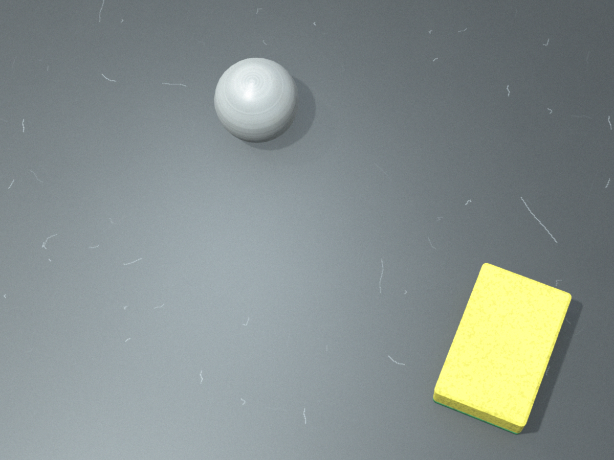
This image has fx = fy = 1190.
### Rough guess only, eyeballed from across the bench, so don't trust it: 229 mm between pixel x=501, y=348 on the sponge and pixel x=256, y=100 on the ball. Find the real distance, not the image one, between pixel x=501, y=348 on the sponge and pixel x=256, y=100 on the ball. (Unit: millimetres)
It comes to 260 mm.

